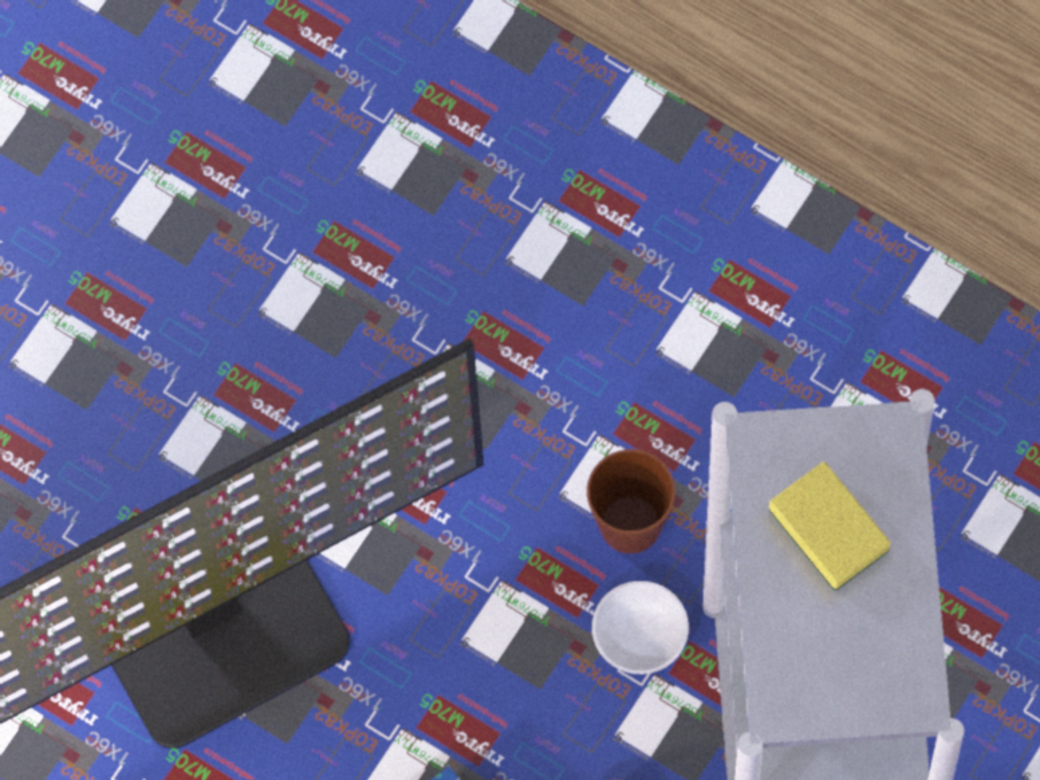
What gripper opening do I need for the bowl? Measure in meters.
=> 0.09
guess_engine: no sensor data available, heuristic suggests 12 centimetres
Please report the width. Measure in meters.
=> 0.09
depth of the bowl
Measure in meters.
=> 5.43
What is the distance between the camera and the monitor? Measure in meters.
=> 5.23
